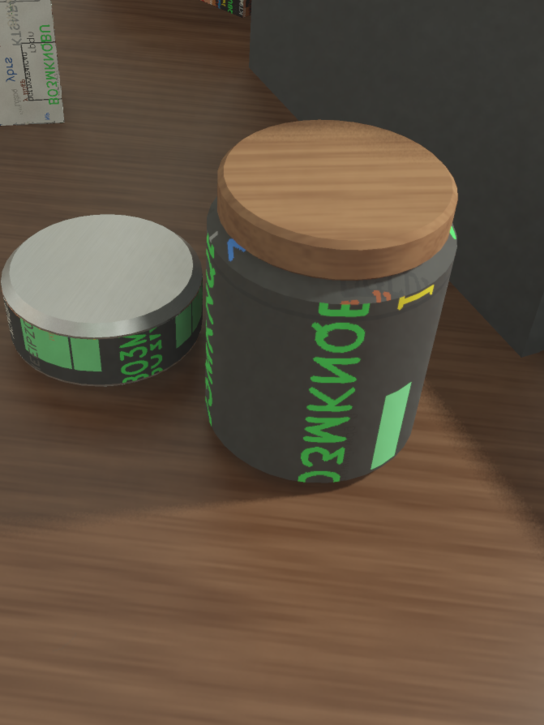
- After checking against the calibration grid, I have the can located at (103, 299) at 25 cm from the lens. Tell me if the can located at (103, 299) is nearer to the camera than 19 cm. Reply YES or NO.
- NO.
